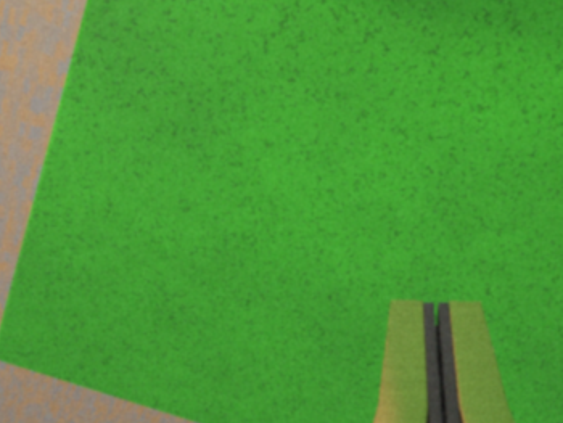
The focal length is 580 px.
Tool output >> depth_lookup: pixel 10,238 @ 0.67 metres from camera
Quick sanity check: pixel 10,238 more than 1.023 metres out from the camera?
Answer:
no
